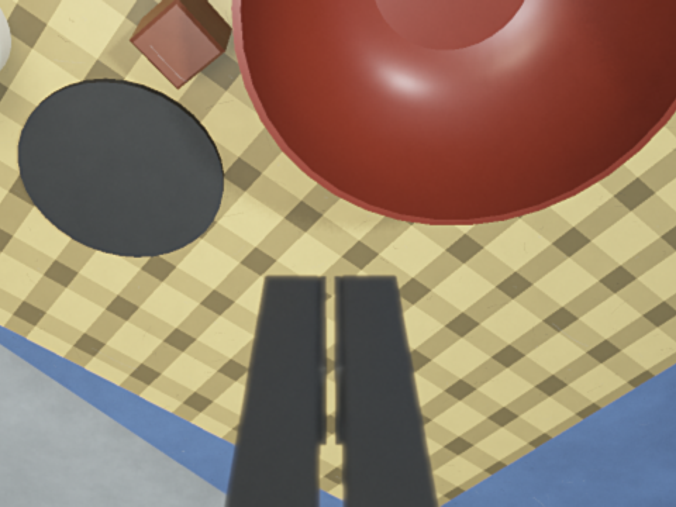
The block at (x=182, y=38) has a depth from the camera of 288 mm.
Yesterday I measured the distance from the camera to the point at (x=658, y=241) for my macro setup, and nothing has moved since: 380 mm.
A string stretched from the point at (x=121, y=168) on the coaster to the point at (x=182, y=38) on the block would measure 87 mm.
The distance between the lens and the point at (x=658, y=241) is 380 mm.
